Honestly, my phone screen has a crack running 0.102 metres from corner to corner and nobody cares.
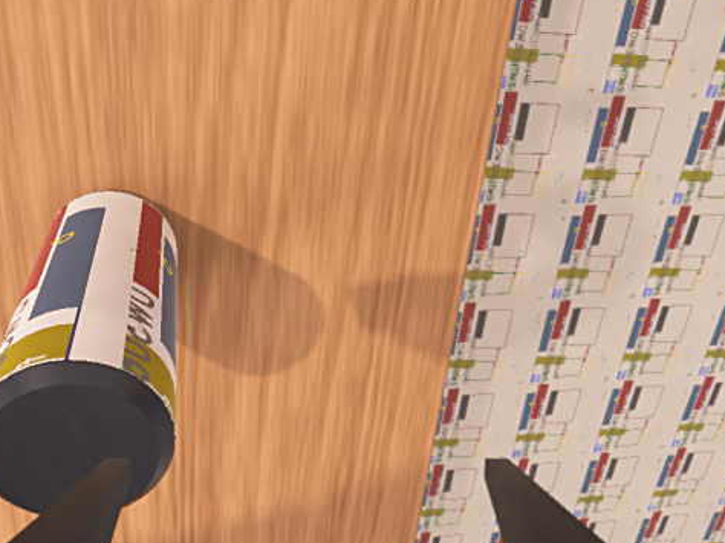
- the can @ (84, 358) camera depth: 0.173 metres
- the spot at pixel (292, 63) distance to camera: 0.279 metres
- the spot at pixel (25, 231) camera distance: 0.283 metres
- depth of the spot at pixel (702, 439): 1.754 metres
